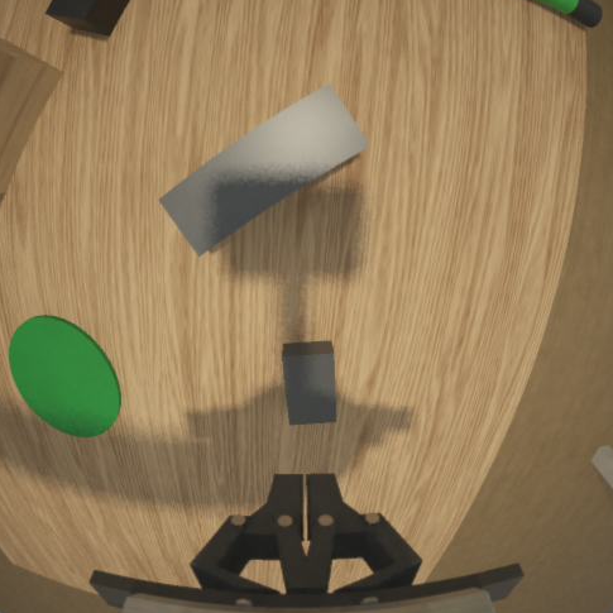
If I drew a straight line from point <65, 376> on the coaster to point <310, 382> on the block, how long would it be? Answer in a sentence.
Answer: The distance is about 160 millimetres.
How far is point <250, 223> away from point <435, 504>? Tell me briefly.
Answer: Approximately 252 millimetres.
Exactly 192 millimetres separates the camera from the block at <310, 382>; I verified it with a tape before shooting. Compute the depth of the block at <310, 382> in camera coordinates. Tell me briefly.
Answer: According to the information above, 192 millimetres.
